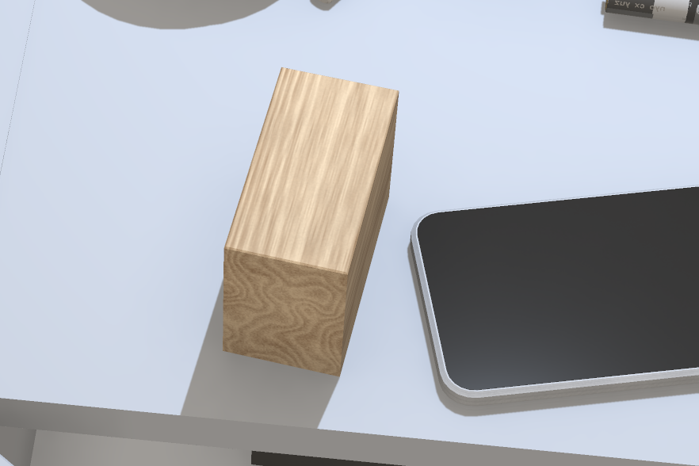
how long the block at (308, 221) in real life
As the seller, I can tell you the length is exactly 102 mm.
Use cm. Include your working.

Real size ≈ 10.2 cm, as given
No estimate is needed, so the answer is 10.2 cm.
